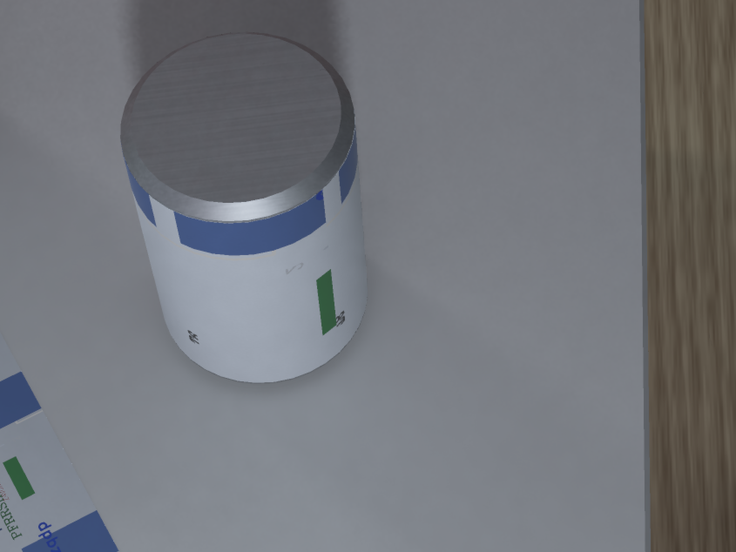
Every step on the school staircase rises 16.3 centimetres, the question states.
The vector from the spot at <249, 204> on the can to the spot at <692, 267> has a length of 96.2 centimetres.
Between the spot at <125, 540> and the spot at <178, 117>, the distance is 14.7 centimetres.
